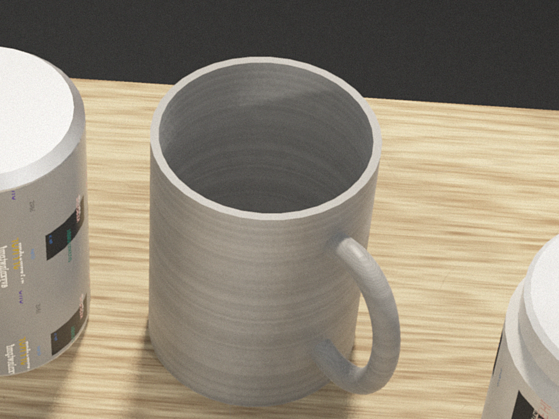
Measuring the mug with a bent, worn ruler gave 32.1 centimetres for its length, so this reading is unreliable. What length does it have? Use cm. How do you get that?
Depth ≈ 66.3 cm
Edges: (247, 57), (281, 404)
Span in pixels = sqrt((281 - 247)^2 + (404 - 57)^2) = 349 px
Focal length ≈ 1780 px
True span = depth * span in pixels / focal length = 66.3 * 349 / 1780 = 13.0 cm
